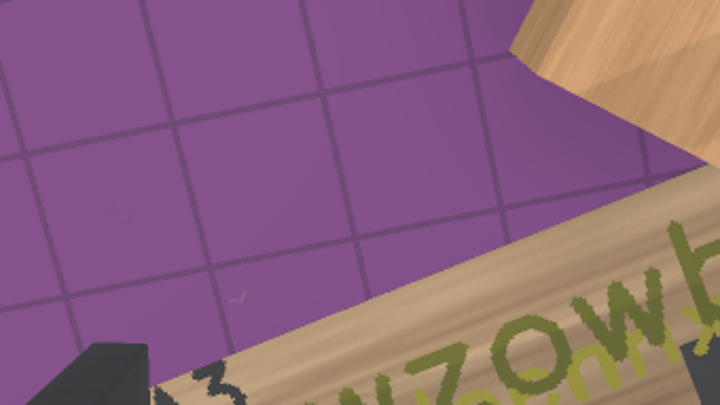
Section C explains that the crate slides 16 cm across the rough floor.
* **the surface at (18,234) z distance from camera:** 24 cm
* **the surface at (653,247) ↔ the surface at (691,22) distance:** 8 cm
